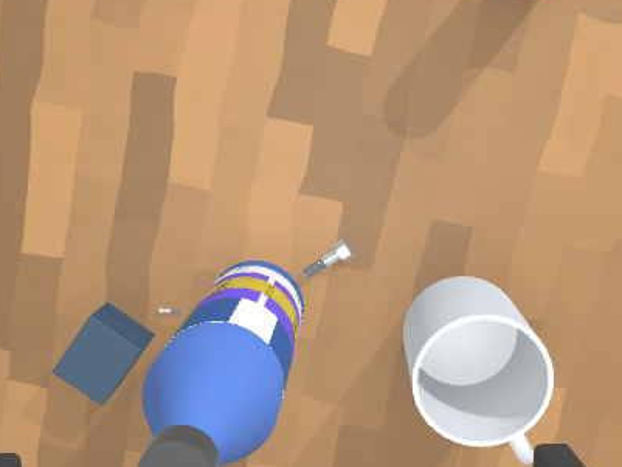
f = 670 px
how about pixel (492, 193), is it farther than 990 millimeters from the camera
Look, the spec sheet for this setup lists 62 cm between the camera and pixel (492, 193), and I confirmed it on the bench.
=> No.
